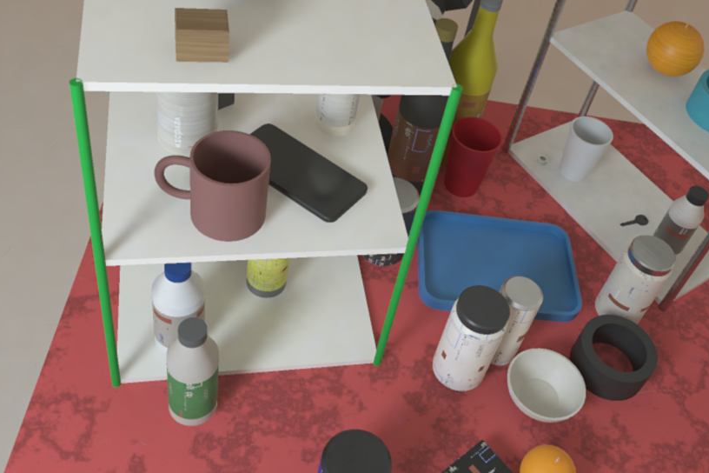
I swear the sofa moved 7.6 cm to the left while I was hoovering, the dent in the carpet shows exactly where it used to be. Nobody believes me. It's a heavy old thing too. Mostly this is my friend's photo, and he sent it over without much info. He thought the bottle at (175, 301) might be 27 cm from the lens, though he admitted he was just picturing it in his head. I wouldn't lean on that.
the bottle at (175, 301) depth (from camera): 92.9 cm
